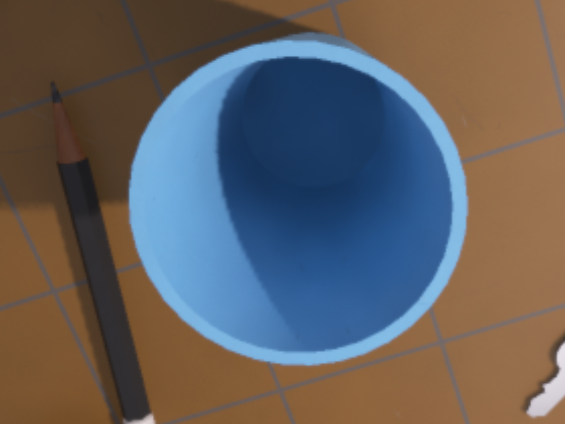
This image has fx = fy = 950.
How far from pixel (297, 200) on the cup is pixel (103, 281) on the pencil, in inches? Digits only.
2.7
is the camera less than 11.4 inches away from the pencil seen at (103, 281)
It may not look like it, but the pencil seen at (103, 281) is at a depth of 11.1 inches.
yes
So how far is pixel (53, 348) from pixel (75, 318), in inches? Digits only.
0.5
